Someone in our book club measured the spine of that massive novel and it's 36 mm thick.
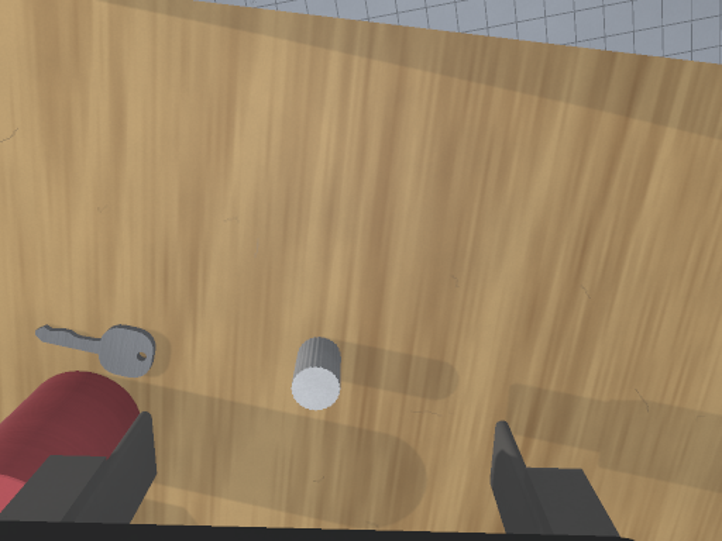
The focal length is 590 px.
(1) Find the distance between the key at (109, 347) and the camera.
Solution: approximately 238 mm
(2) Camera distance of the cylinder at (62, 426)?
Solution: approximately 209 mm
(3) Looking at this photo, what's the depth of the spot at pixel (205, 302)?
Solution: approximately 237 mm
